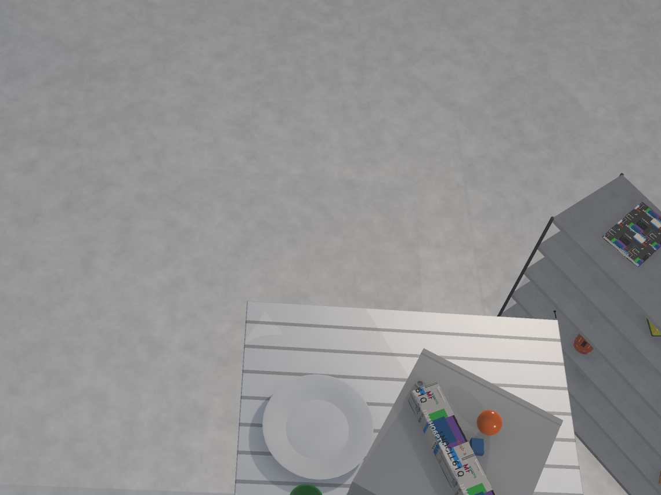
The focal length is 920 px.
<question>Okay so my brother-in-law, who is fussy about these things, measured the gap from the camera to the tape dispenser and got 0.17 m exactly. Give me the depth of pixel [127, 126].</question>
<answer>3.3 m.</answer>
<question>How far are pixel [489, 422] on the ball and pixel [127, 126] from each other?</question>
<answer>2.2 m.</answer>
